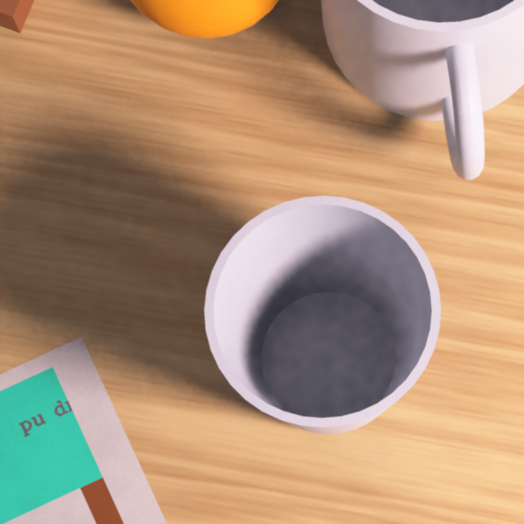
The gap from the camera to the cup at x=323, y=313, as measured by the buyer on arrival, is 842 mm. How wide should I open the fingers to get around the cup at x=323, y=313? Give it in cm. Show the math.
Depth: about 84.2 cm (from the question)
Endpoints: (240, 394), (404, 229)
Span in the image = sqrt((404 - 240)^2 + (394 - 229)^2) = 233 px
Focal length: about 2560 px
Real span = depth * span in the image / focal length = 84.2 * 233 / 2560 = 7.7 cm
